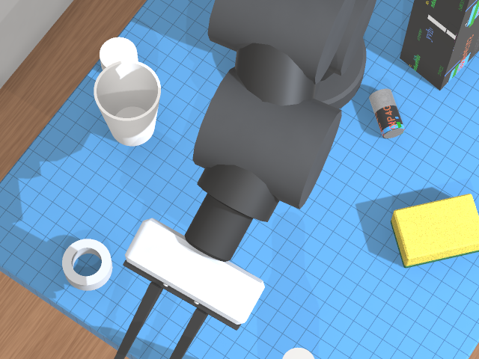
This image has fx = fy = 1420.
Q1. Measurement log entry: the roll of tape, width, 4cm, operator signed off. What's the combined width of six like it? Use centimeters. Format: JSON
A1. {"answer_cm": 24}

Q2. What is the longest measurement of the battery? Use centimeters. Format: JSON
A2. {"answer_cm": 4}

